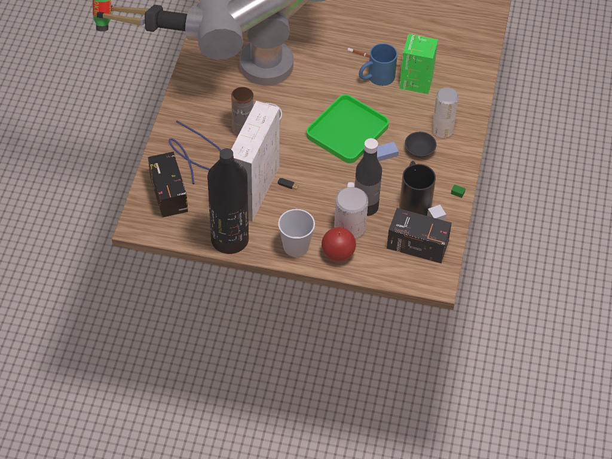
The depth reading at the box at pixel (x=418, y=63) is 360 cm.
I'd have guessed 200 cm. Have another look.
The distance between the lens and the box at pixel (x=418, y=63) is 360 cm.
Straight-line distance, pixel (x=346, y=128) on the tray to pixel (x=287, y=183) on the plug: 23 cm.
